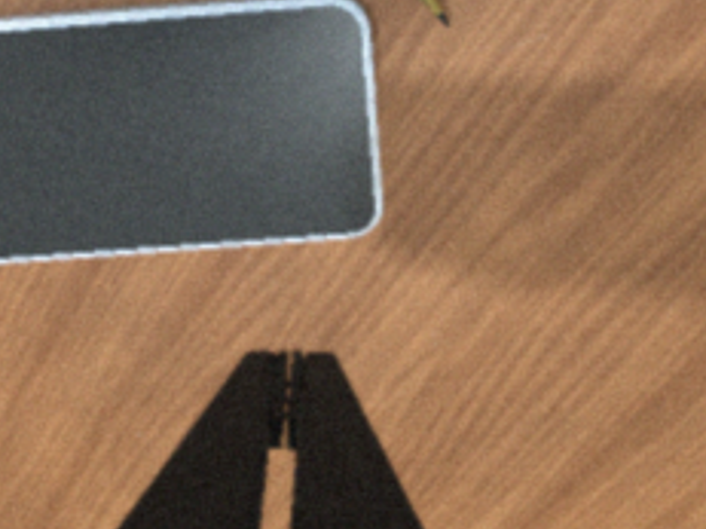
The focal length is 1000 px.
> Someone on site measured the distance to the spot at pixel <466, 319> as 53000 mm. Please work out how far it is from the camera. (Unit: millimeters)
Roughly 334 mm. The 53000 mm figure must have the wrong number or unit.
